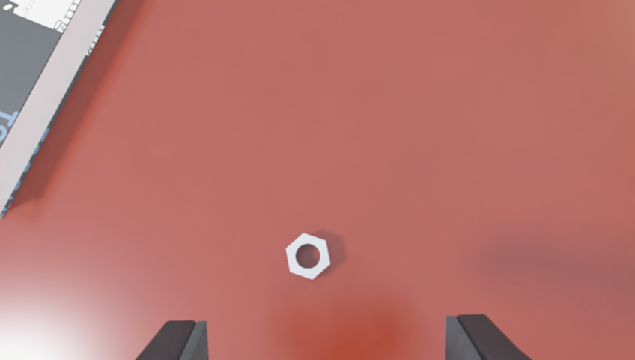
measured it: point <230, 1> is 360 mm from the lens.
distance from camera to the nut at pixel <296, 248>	313 mm
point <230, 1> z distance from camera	360 mm
